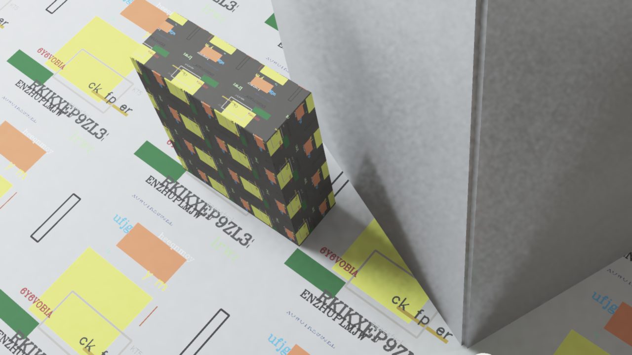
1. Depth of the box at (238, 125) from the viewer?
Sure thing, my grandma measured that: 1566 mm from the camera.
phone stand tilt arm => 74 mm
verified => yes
1566 mm
